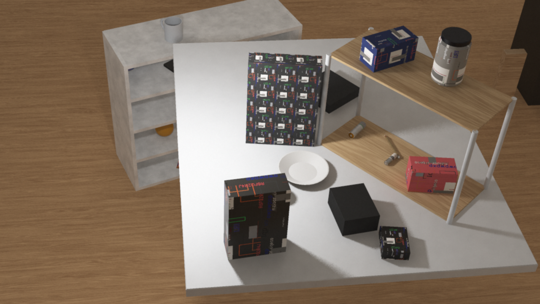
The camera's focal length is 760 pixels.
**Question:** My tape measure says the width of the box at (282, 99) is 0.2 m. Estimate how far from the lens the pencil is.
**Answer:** 2.22 m

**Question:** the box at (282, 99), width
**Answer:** 0.2 m

